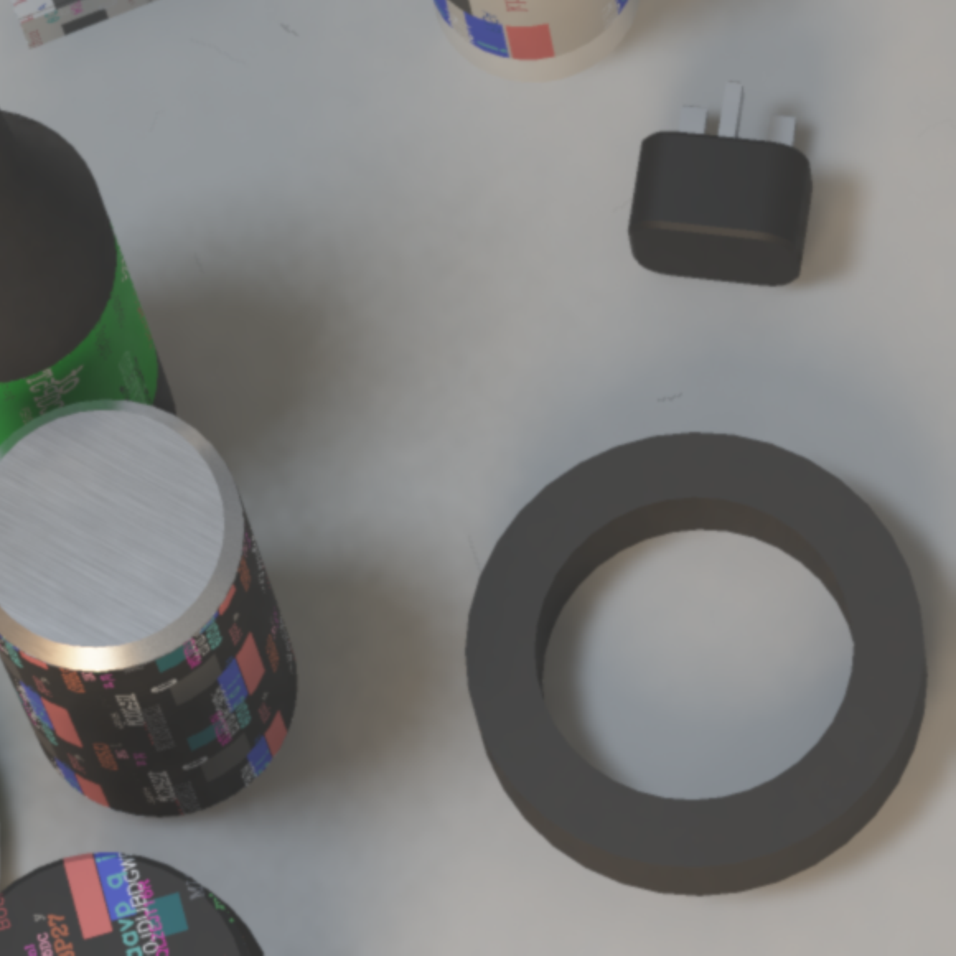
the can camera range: 180 cm
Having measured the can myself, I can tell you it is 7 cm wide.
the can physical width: 7 cm
